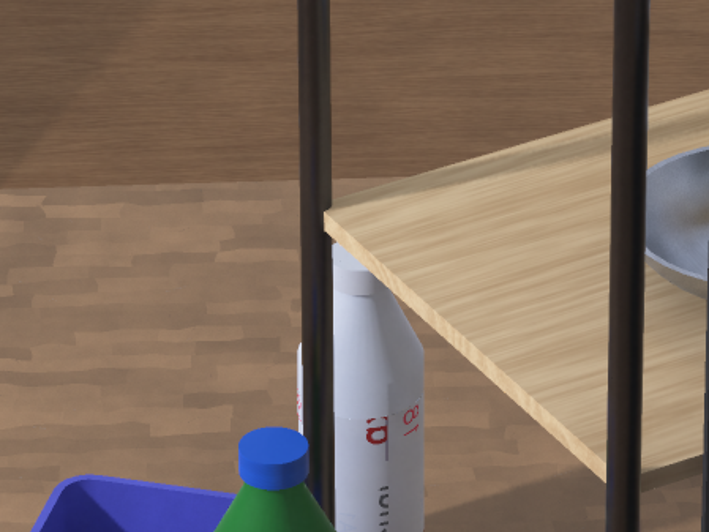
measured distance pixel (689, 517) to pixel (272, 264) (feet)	1
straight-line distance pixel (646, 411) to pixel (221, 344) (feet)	2
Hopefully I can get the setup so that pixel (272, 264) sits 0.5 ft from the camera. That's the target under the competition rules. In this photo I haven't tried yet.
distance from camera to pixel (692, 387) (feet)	8.6
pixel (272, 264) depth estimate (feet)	10.6
